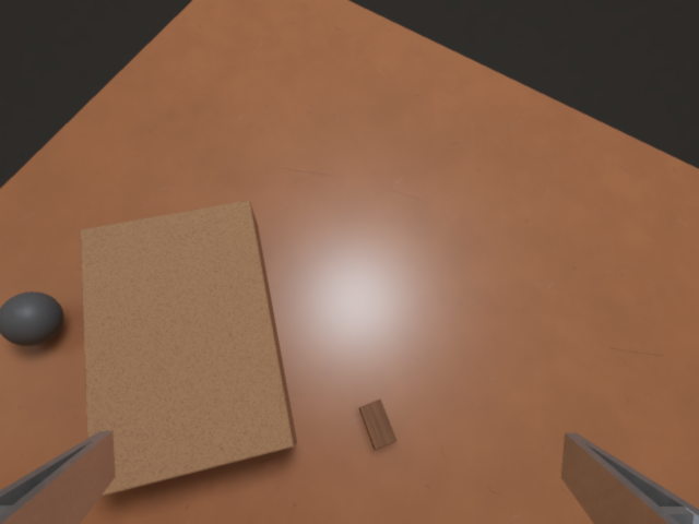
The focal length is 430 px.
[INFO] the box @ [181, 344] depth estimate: 31.4 cm
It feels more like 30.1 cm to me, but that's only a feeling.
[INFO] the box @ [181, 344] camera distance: 31.4 cm
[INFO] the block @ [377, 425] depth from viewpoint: 34.1 cm
